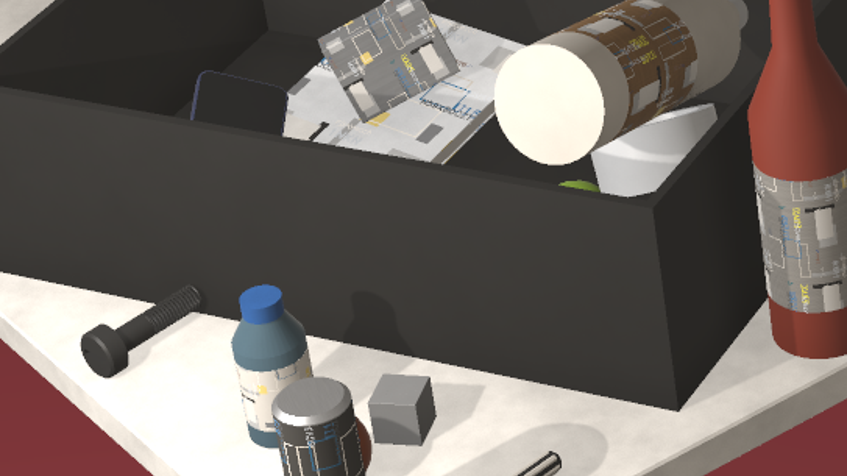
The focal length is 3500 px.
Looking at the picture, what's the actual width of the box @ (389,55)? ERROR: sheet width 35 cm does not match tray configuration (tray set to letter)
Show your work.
Depth ≈ 276.1 cm
Edges: (338, 82), (437, 28)
Size in the image = sqrt((437 - 338)^2 + (82 - 28)^2) = 113 px
True size = depth * size in the image / focal length = 276.1 * 113 / 3500 = 8.9 cm
